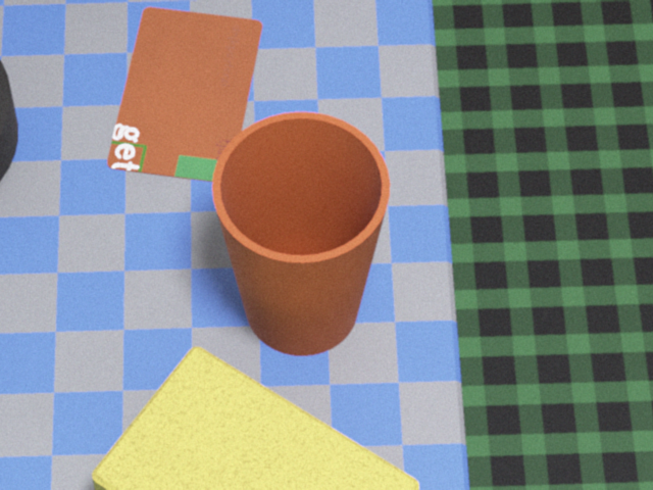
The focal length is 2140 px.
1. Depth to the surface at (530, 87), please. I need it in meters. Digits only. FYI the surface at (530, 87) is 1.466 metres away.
1.466
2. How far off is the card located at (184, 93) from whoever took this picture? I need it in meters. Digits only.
0.795
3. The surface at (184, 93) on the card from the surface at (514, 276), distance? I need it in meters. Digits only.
0.625
